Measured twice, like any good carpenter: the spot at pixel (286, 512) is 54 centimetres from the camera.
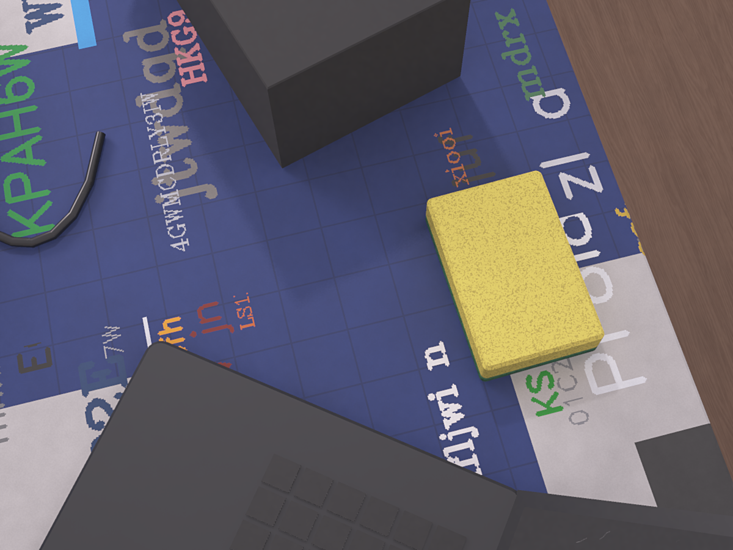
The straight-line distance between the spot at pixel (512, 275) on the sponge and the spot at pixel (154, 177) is 22.7 centimetres.
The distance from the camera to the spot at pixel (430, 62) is 61.8 centimetres.
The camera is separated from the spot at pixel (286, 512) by 54 centimetres.
